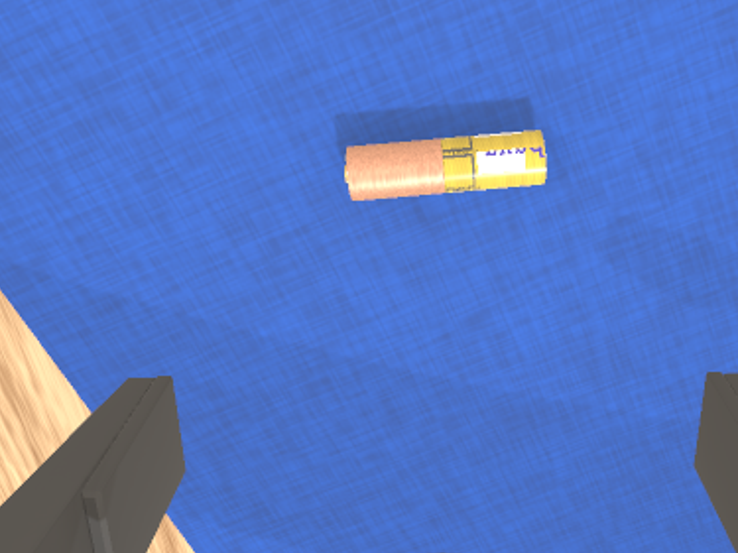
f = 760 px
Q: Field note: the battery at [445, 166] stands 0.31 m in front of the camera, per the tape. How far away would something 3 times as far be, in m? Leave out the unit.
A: 0.93
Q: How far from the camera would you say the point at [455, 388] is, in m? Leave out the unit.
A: 0.384
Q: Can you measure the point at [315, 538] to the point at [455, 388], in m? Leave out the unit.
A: 0.12
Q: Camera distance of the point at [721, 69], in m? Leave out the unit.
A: 0.308
